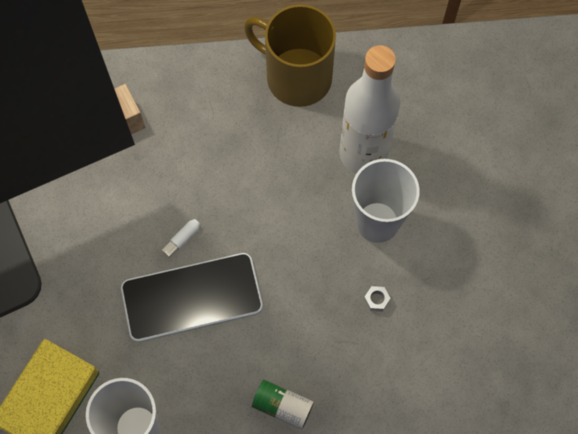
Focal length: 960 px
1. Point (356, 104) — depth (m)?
1.022
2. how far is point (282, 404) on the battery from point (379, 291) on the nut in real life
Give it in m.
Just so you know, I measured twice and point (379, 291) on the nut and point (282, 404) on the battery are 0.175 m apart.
0.175
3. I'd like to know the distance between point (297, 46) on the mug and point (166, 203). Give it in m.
0.262
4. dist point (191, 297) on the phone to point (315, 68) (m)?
0.302
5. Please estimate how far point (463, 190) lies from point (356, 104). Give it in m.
0.212
